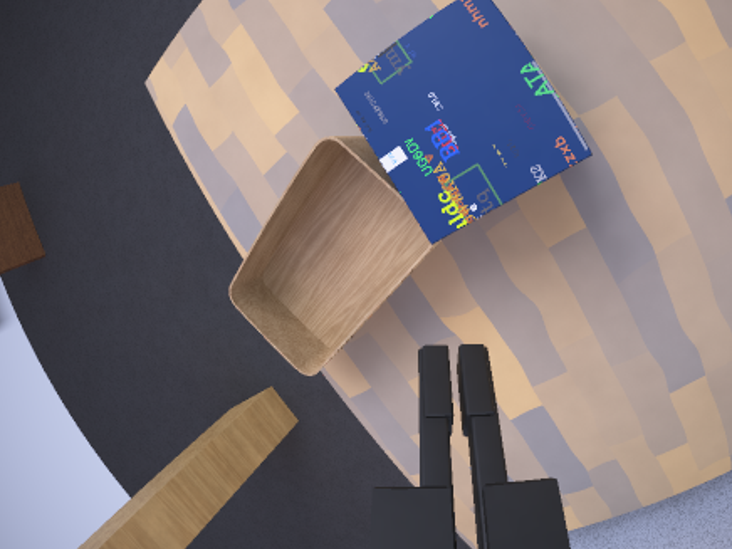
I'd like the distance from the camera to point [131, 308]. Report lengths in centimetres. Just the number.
198

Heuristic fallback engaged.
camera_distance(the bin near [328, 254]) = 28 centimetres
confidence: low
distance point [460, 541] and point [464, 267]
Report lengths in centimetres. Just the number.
174.6

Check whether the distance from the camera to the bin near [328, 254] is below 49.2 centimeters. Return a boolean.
true

